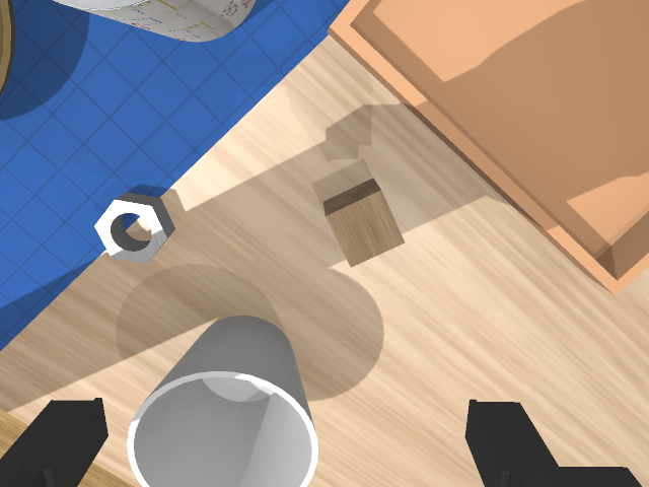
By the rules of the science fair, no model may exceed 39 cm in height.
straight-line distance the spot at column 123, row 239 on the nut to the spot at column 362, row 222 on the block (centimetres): 13
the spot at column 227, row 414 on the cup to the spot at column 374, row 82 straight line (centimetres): 21
